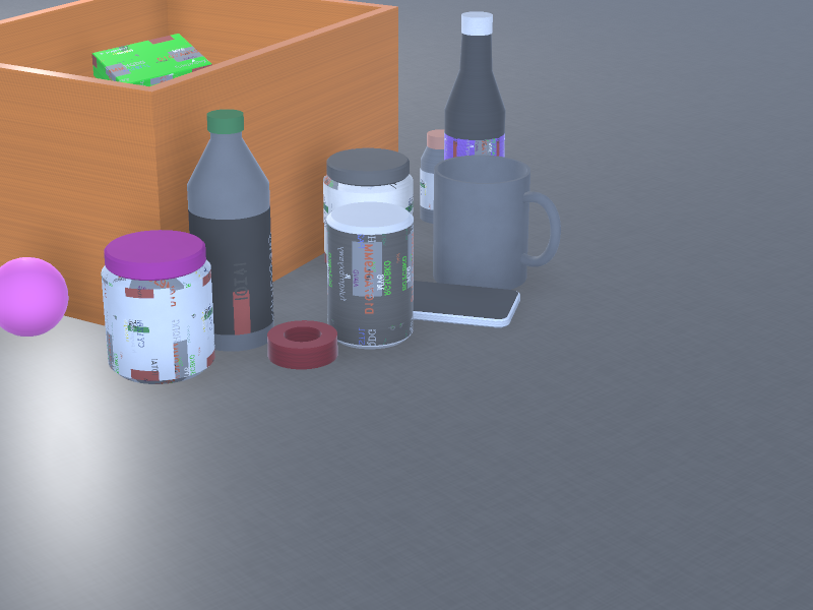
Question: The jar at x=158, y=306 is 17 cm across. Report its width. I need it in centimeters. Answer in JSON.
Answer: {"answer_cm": 17}

